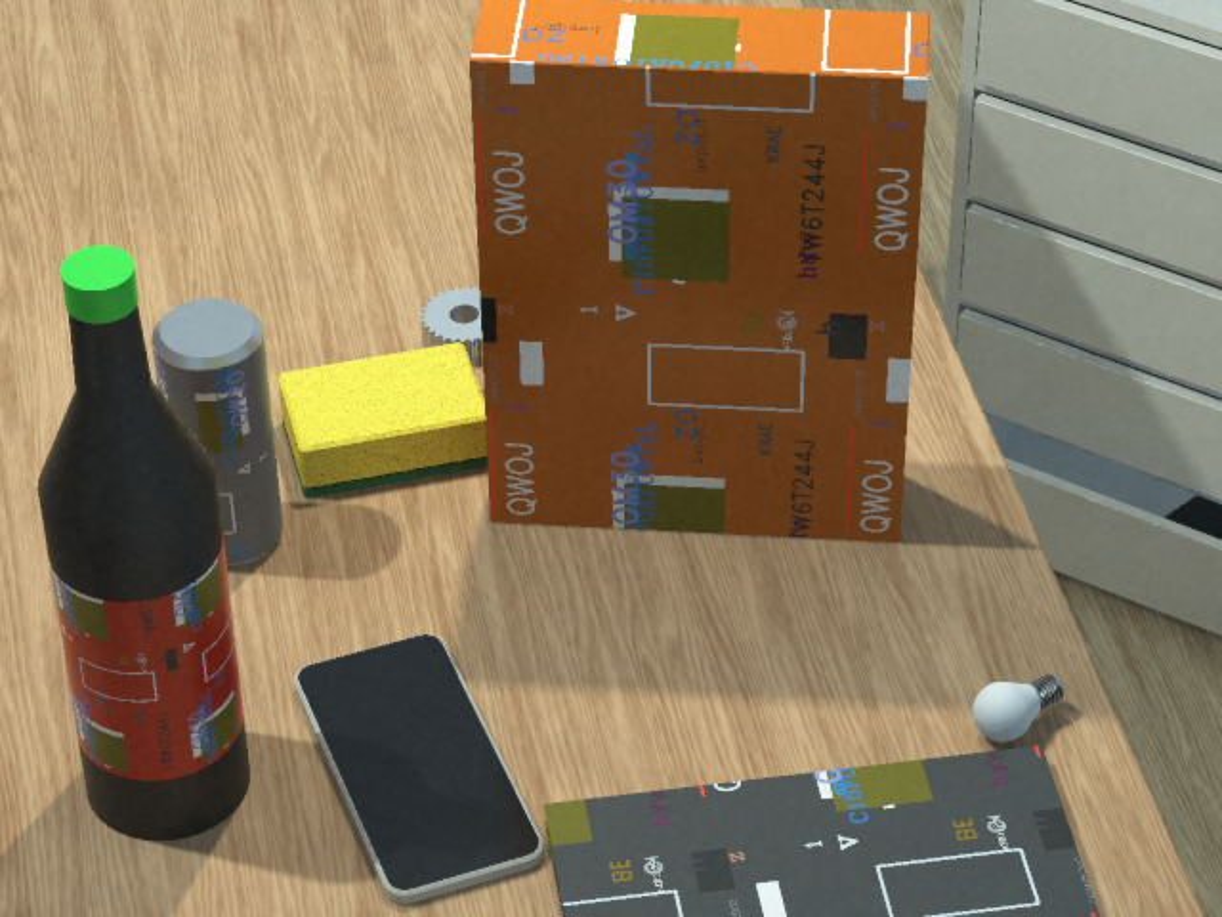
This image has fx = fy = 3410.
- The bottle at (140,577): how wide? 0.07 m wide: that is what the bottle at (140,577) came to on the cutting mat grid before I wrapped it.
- 0.07 m wide.
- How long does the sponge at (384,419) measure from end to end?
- It's 0.1 m long.
